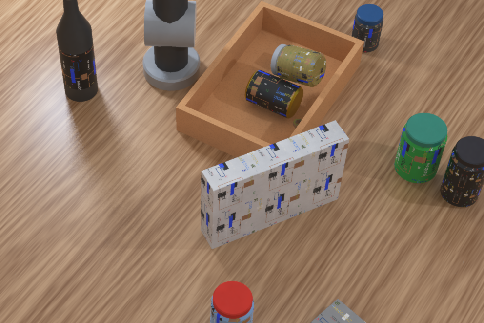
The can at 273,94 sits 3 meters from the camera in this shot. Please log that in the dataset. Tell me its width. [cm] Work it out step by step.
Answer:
Distance from the camera = 300.0 cm (given)
Edges: (267, 109), (280, 78)
Span in pixels = √((280 − 267)² + (109 − 78)²) = 34 px
Focal length ≈ 1020 px
Actual span = distance from the camera × span in pixels ÷ focal length = 300.0 × 34 ÷ 1020 = 10.0 cm
